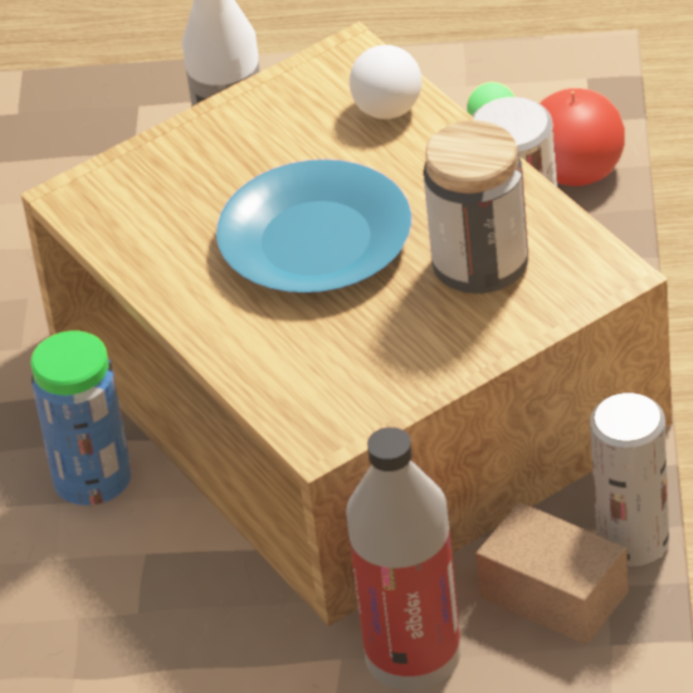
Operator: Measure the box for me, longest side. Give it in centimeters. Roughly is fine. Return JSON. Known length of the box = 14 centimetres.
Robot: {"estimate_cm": 14}
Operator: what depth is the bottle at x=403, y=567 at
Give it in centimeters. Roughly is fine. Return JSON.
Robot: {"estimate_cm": 313}
